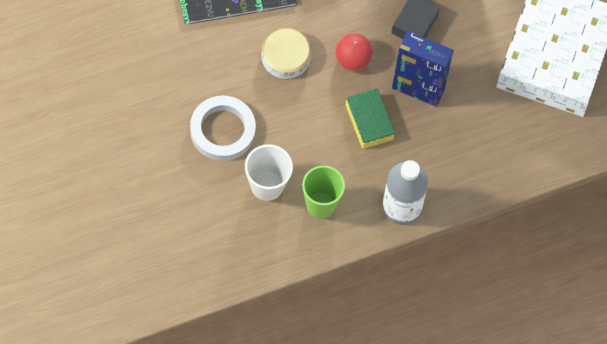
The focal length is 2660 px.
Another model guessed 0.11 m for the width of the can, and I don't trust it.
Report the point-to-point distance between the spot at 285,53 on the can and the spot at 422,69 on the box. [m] about 0.25 m
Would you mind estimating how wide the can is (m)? about 0.08 m
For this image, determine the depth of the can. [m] about 4.58 m
